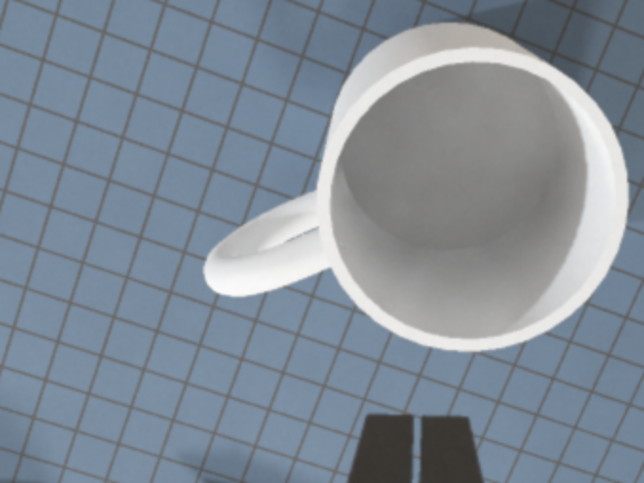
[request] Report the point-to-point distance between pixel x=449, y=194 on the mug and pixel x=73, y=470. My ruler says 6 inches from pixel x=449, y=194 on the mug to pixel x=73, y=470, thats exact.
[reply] 6 inches
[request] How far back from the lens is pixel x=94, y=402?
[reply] approx. 13 inches
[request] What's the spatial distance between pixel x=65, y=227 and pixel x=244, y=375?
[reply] approx. 3 inches
